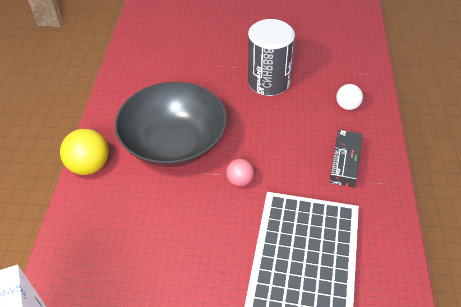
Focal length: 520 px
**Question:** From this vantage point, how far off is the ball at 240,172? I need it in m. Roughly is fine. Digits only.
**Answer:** 0.74

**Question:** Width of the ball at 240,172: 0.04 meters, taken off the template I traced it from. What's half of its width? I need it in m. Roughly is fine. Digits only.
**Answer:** 0.02

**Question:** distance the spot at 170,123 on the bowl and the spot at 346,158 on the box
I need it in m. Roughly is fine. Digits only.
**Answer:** 0.3

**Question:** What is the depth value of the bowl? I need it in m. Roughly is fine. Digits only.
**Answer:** 0.88

